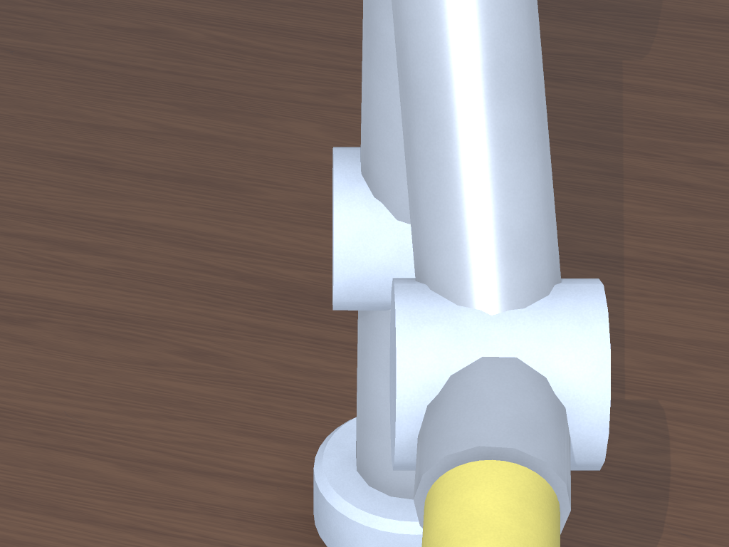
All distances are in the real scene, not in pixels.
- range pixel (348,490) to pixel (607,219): 31 cm.
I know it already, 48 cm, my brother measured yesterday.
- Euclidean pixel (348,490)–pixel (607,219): 48 cm.
